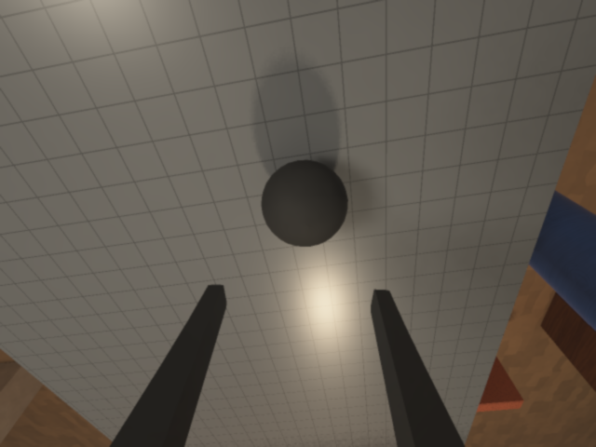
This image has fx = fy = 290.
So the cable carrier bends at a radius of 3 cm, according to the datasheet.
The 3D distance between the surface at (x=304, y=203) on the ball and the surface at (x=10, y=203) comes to 23 cm.
